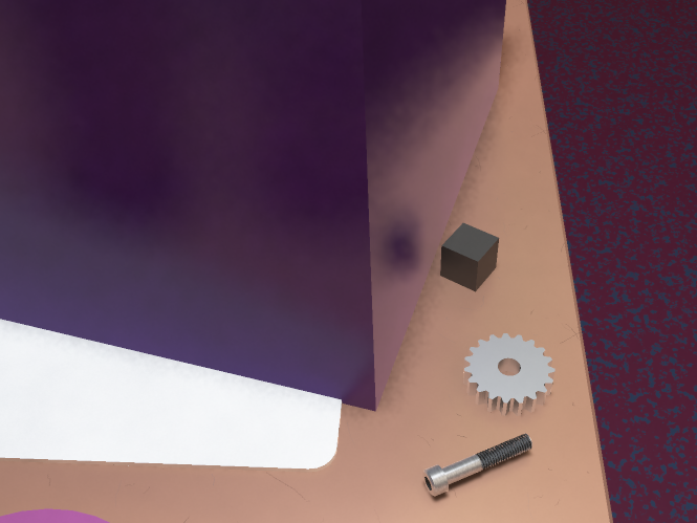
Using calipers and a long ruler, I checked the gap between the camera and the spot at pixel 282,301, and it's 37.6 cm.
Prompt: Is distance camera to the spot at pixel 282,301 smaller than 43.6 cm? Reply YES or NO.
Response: YES

